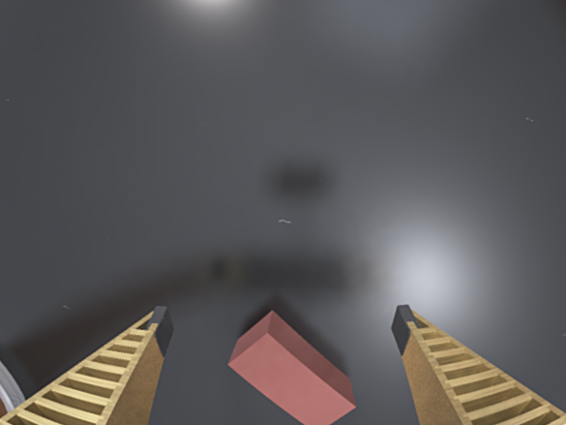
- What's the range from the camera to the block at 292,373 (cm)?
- 13.4 cm
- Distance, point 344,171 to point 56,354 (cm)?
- 23.6 cm
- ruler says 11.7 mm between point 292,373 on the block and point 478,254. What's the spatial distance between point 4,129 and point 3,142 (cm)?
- 1 cm
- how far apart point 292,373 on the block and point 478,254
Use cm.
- 11.7 mm can't be right. It looks like about 11.7 cm.
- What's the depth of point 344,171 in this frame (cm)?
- 14.9 cm
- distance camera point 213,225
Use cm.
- 15.6 cm
